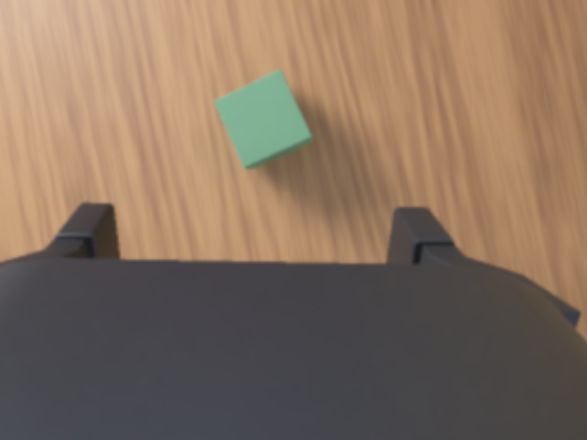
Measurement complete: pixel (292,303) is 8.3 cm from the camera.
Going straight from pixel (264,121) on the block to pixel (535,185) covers 21.3 cm.
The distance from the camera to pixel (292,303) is 8.3 cm.
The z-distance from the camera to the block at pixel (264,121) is 31.8 cm.
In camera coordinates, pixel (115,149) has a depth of 37.6 cm.
